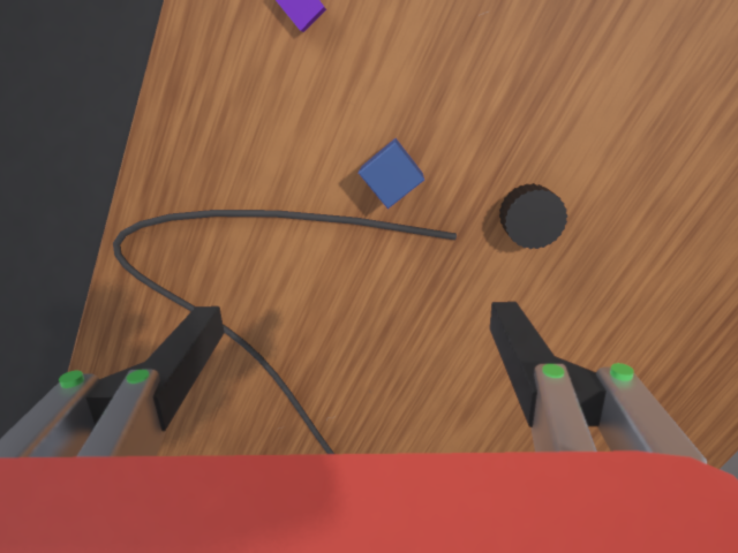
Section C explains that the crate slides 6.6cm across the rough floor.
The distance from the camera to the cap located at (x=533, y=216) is 31cm.
